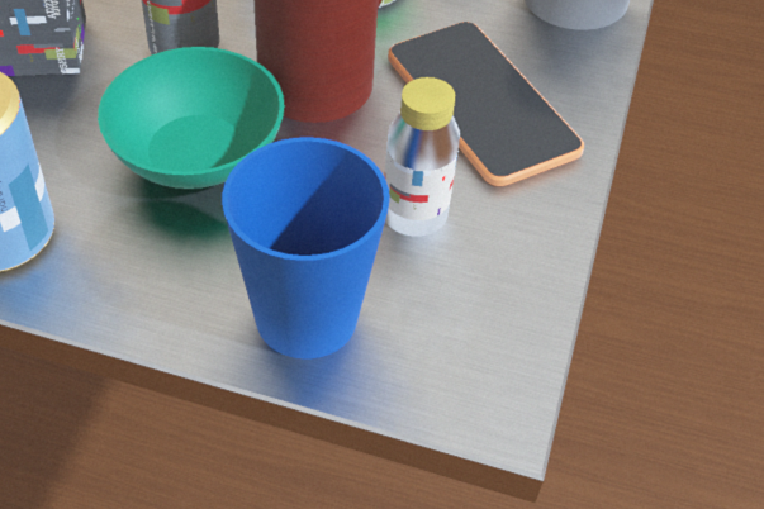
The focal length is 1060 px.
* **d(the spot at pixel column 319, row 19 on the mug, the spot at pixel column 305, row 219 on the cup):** 14 cm
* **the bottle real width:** 4 cm
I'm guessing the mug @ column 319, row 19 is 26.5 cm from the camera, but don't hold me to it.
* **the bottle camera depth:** 61 cm
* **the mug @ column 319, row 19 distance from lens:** 66 cm
